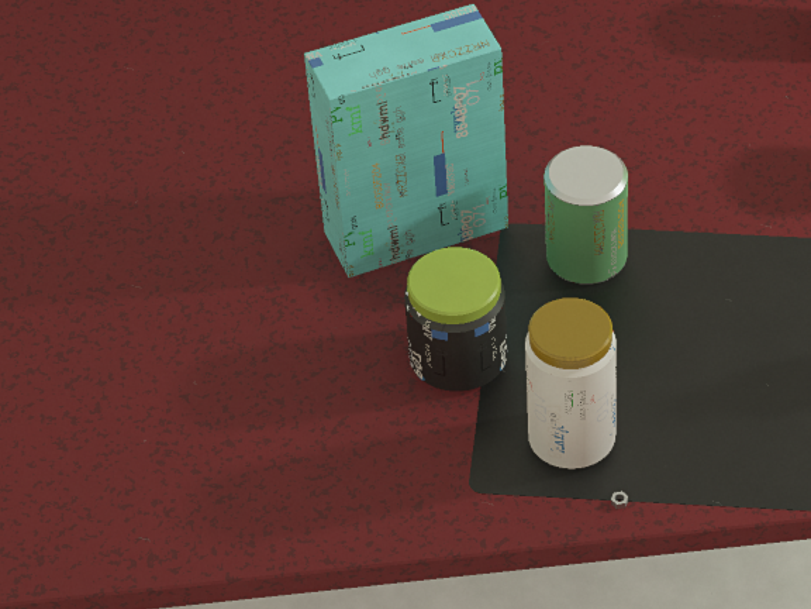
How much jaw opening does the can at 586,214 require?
0.07 metres
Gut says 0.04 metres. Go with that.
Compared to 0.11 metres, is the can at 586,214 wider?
no
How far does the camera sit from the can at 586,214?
2.41 metres
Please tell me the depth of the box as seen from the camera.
2.39 metres
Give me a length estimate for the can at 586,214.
0.12 metres
